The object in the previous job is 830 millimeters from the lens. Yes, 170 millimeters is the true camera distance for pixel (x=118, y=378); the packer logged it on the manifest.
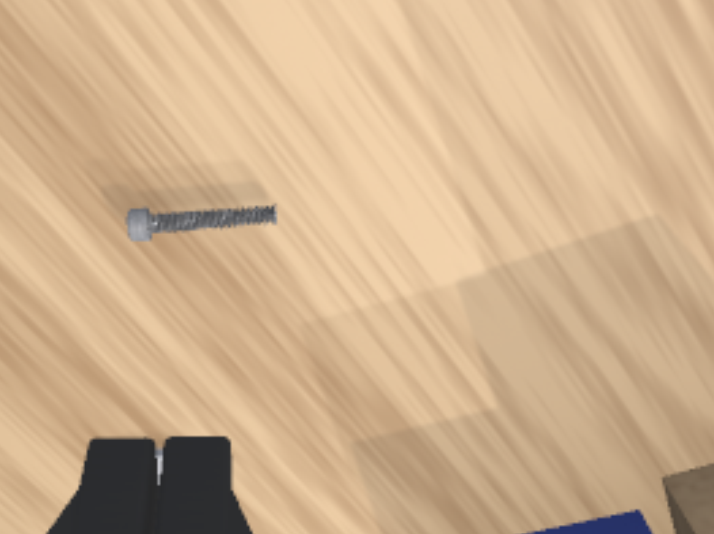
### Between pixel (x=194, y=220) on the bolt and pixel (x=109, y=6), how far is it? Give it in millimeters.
roughly 39 mm

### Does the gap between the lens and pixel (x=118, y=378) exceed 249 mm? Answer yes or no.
no

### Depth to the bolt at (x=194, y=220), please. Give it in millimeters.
roughly 151 mm

